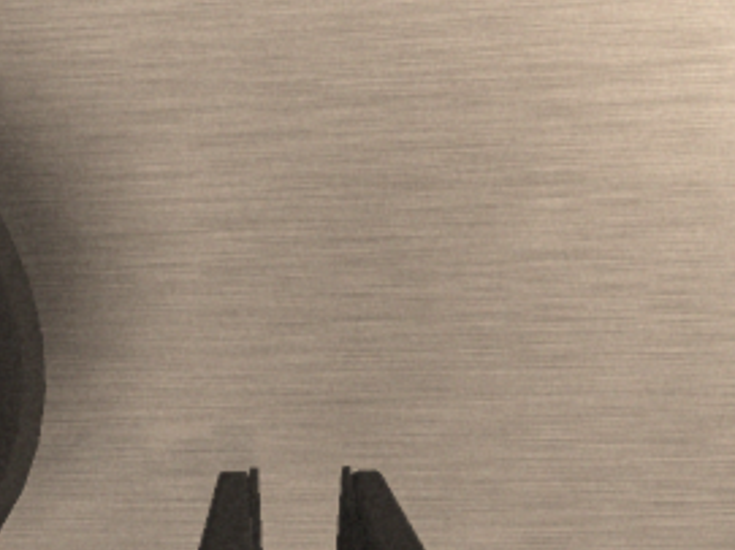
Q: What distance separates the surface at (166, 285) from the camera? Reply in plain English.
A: It's roughly 15.6 cm from the lens.
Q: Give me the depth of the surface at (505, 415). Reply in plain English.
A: I'd estimate 16.2 cm.
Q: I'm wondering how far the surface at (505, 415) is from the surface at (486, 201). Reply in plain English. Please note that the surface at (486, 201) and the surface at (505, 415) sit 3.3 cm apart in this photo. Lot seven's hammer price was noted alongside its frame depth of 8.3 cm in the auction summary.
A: Straight line: 3.3 cm.
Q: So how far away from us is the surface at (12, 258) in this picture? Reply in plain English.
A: It's 13.6 cm away.
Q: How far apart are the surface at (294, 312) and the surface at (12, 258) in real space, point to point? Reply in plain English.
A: It comes to 4.4 cm.
